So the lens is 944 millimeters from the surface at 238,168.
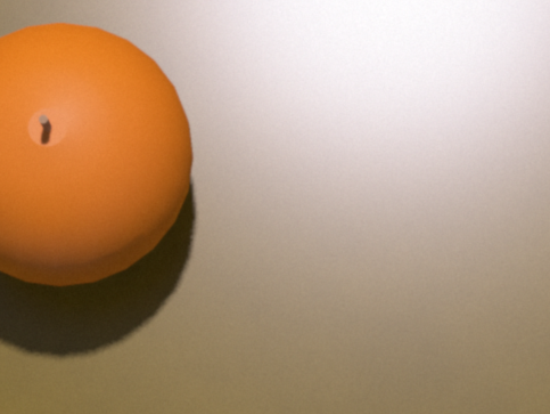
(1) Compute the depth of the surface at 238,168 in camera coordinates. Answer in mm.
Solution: 944 millimeters
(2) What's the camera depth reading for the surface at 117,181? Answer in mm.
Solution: 880 millimeters
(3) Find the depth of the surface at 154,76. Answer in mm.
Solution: 897 millimeters
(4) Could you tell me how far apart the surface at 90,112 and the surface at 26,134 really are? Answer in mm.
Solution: 19 millimeters
